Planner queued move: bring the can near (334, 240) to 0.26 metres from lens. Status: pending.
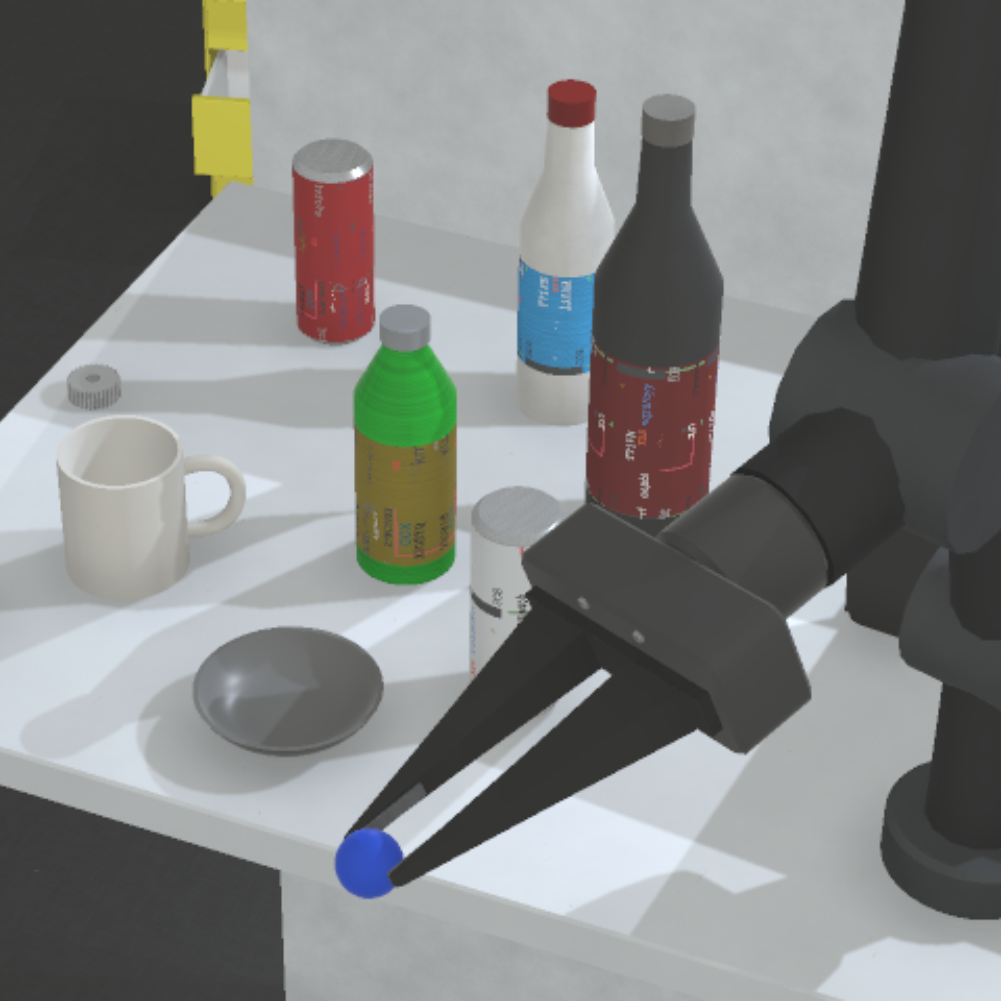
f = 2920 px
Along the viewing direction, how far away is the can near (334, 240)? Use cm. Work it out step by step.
Real size ≈ 5.1 cm
Opposite edges: (296, 242), (373, 241)
Size in the image = √((373 − 296)² + (242 − 241)²) = 77 px
Distance = focal length × real size / size in the image = 2920 × 5.1 / 77 = 193.4 cm
